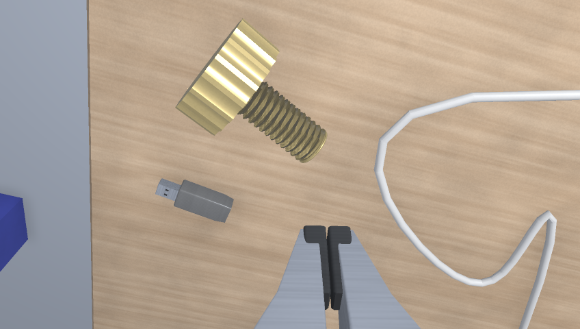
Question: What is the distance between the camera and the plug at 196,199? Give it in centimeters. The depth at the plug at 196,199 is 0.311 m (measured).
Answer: 31.1

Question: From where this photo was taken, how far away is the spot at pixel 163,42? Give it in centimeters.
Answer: 26

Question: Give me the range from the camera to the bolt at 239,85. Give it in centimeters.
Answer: 21

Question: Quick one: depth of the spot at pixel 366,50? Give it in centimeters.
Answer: 25.7

